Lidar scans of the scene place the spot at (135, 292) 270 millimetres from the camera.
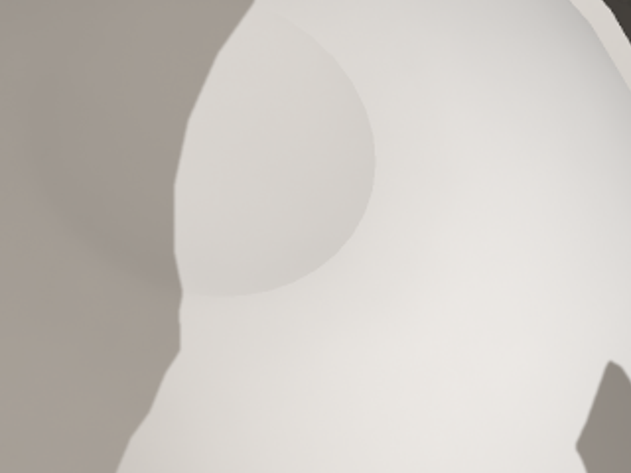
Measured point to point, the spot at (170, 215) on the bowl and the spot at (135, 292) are 26 millimetres apart.
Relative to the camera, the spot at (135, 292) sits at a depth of 270 millimetres.
